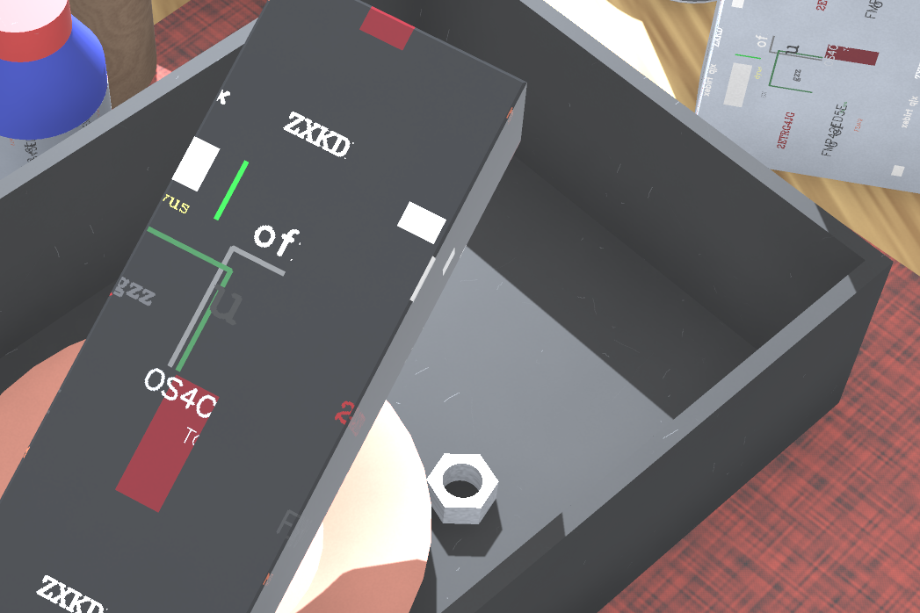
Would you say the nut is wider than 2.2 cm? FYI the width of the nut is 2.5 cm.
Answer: Yes.
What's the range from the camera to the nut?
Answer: Roughly 72.9 cm.
